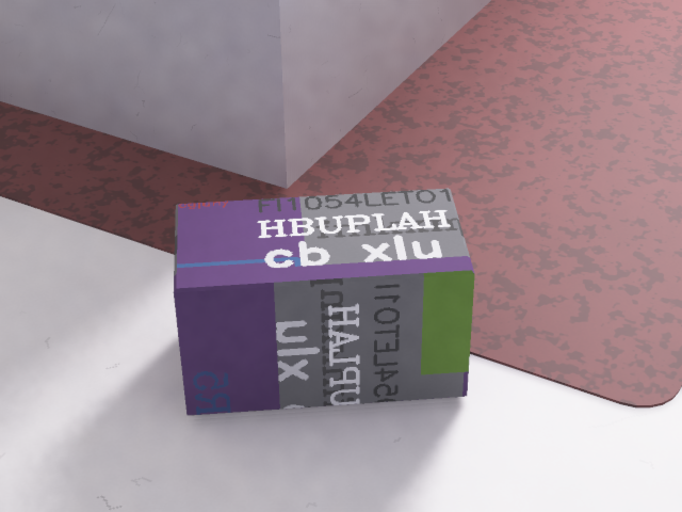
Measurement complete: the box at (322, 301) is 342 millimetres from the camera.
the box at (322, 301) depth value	342 millimetres
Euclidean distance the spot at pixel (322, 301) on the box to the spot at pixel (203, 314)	32 millimetres
